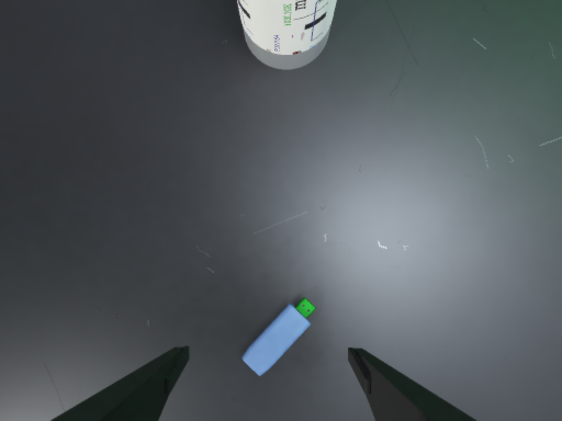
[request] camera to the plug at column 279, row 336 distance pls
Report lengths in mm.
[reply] 161mm
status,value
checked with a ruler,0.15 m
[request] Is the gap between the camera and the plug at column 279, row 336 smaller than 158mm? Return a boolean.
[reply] true
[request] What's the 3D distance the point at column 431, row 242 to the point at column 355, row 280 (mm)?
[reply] 40mm
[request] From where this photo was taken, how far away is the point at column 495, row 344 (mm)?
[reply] 154mm
